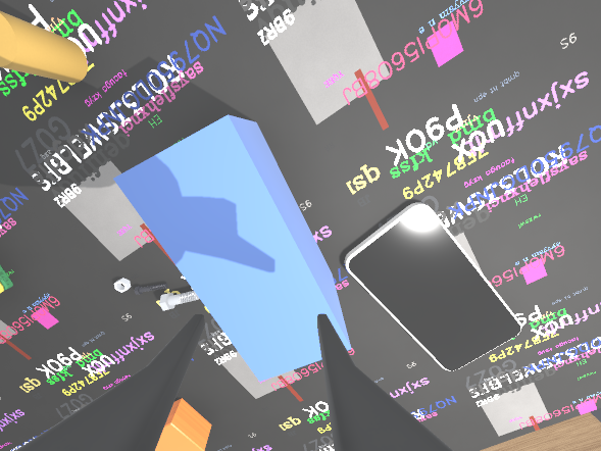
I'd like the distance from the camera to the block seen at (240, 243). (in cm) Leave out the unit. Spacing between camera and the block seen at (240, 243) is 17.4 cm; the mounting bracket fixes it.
17.4
